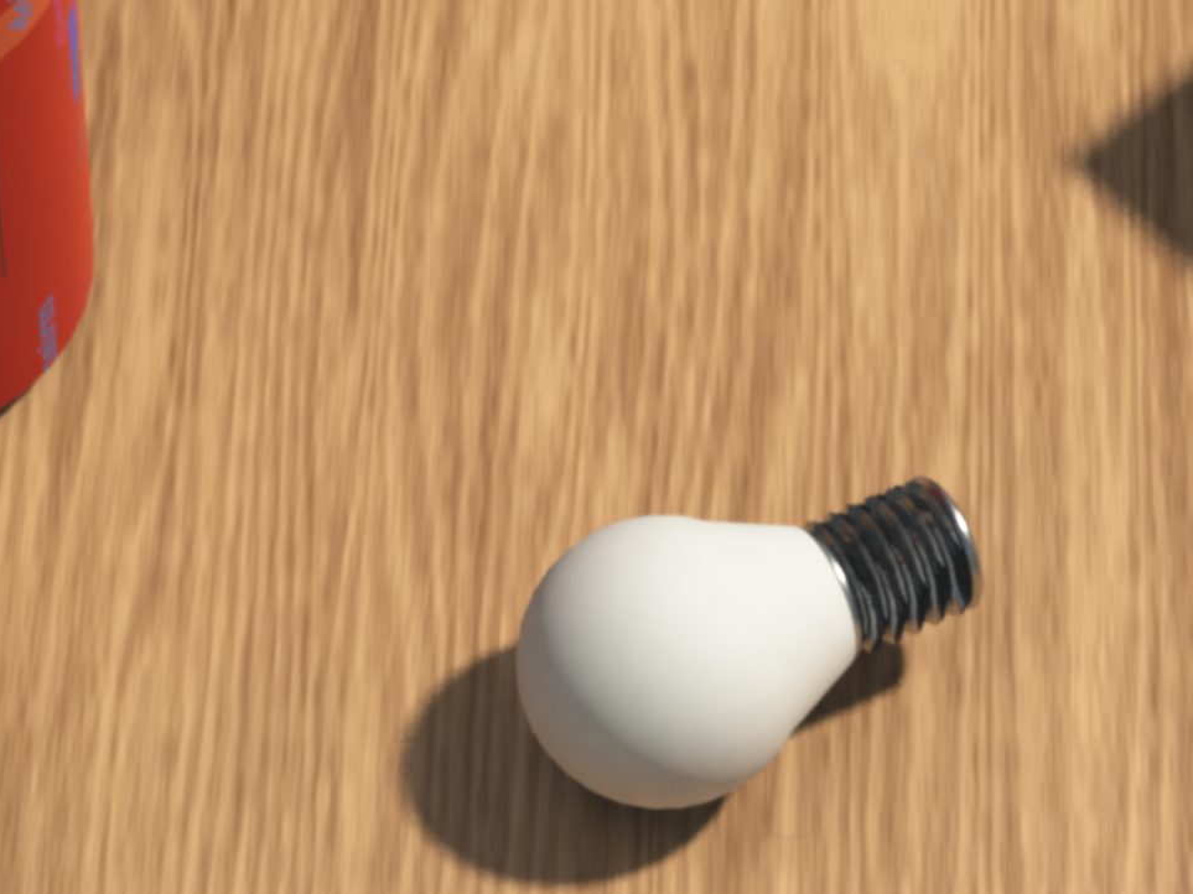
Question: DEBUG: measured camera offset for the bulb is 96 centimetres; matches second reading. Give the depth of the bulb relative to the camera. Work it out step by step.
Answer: Distance = 96.0 cm (your figure)
There's nothing to calculate: the depth is 96.0 cm.
